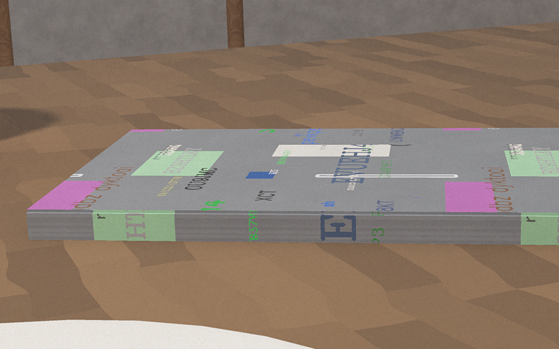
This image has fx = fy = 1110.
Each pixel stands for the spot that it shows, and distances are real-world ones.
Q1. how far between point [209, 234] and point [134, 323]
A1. 0.115 meters

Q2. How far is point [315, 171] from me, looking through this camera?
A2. 0.399 meters

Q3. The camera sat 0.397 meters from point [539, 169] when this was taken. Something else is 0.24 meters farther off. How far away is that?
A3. 0.637 meters

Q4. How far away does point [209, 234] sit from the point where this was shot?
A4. 0.359 meters

